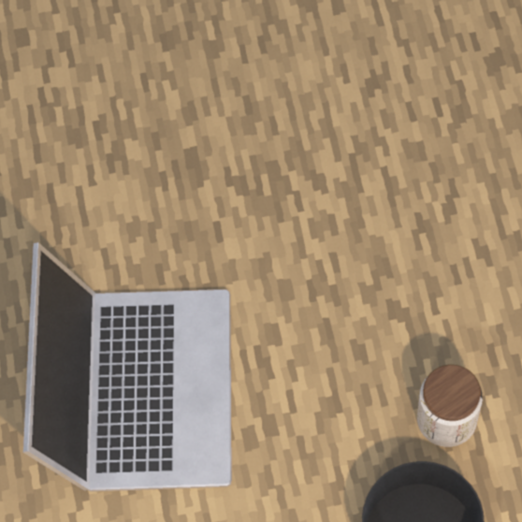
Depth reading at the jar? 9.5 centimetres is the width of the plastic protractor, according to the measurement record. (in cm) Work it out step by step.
Real span ≈ 8.6 cm
Edges: (419, 400), (479, 410)
Span in pixels = √((479 − 419)² + (410 − 400)²) = 61 px
Focal length ≈ 1630 px
Depth = focal length × real span / span in pixels = 1630 × 8.6 / 61 = 229.8 cm
